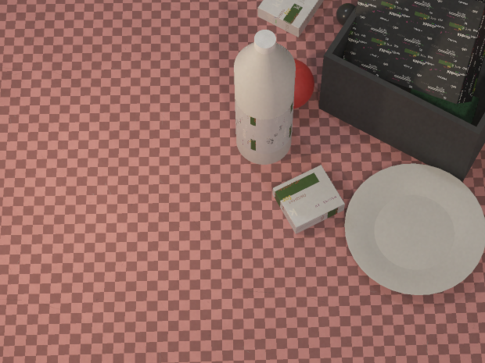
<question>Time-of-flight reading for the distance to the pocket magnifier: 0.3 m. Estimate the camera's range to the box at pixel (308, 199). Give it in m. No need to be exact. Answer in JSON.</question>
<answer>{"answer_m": 1.9}</answer>
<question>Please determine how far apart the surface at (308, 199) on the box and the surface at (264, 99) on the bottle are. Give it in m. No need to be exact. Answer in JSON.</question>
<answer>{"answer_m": 0.2}</answer>
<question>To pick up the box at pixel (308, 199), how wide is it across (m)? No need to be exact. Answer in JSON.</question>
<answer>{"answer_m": 0.1}</answer>
